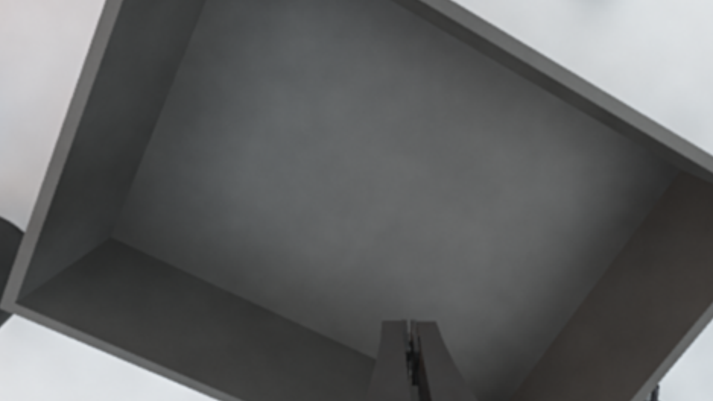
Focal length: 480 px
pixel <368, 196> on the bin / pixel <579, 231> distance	11.5 cm
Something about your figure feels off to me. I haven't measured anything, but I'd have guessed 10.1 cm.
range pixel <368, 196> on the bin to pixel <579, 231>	11.5 cm
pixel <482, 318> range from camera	27 cm
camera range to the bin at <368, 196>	25.1 cm
